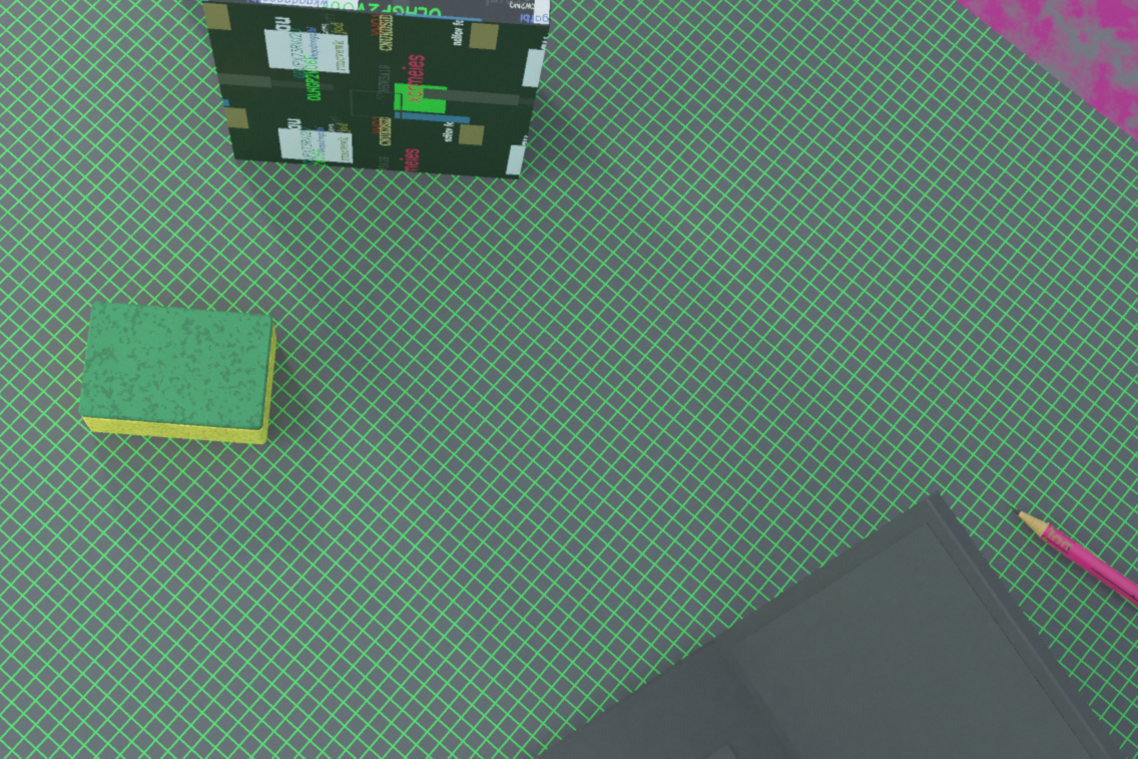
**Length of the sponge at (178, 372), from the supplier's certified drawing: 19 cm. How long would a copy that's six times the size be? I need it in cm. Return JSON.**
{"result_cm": 114}

